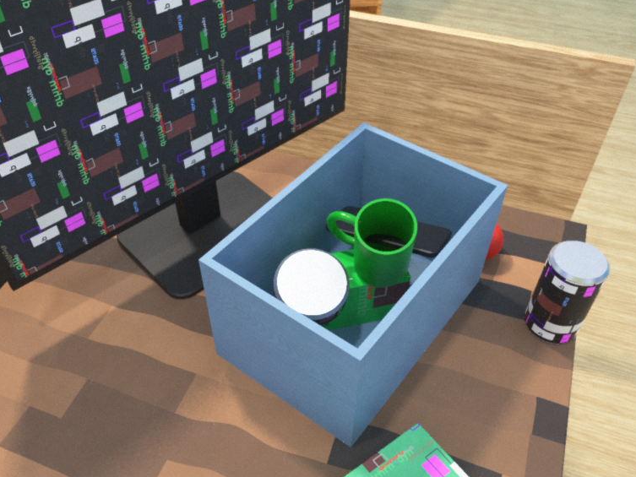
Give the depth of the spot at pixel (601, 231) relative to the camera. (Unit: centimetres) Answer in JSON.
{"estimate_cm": 179.8}
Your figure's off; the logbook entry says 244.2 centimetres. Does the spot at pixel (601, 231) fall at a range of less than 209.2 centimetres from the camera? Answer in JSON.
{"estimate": false}
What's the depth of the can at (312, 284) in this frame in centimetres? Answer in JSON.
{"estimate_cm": 94.9}
